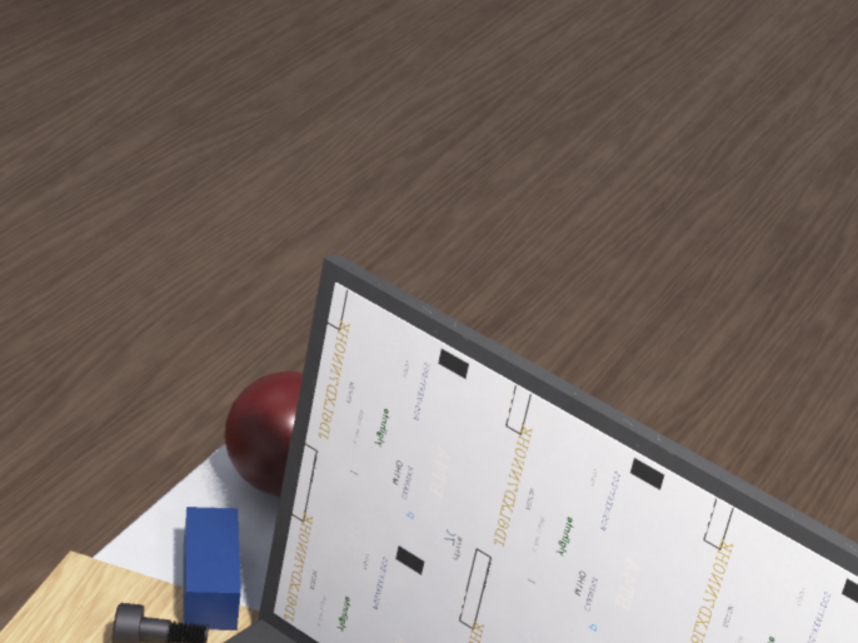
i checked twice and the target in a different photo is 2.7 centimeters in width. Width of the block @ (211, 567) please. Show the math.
Depth ≈ 100.1 cm
Endpoints: (184, 568), (239, 568)
Apparent size = 239 - 184 = 55 px
Focal length ≈ 2060 px
True size = depth · apparent size / focal length = 100.1 · 55 / 2060 = 2.7 cm
